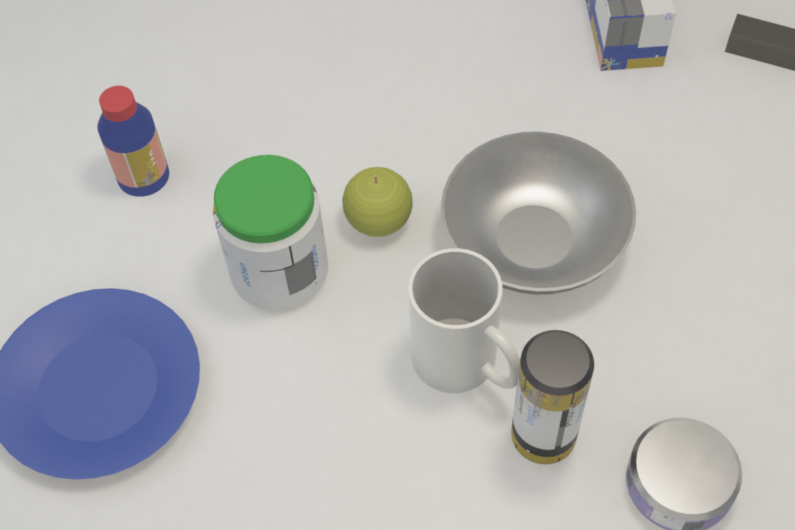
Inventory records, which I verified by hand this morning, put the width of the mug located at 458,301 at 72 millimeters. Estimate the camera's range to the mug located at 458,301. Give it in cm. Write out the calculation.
True size ≈ 7.2 cm (your figure)
Opposite edges: (410, 324), (499, 316)
Size in the image = √((499 − 410)² + (324 − 316)²) = 89 px
Focal length ≈ 1180 px
Distance = focal length × true size ÷ size in the image = 1180 × 7.2 ÷ 89 = 95.5 cm
